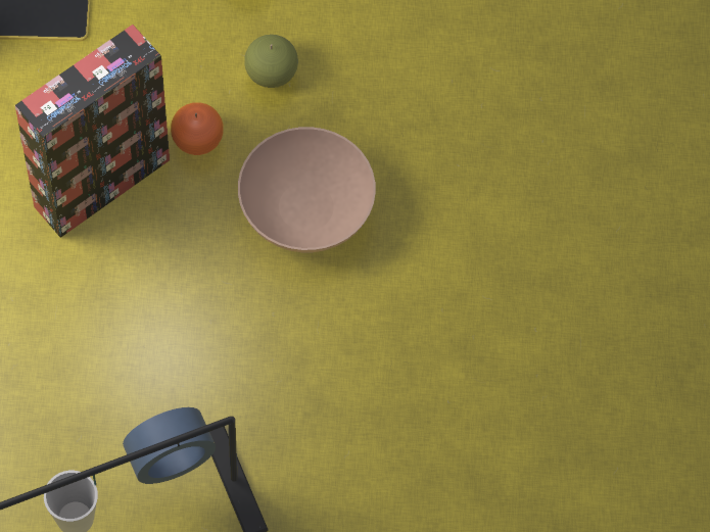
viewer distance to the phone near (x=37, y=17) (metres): 3.7
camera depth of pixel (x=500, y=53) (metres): 3.7
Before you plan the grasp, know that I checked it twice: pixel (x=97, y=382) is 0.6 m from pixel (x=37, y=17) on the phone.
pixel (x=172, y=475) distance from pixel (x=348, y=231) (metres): 0.5
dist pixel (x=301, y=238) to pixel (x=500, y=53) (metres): 0.4
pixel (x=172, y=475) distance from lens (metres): 3.6
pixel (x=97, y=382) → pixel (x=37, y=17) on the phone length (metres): 0.6
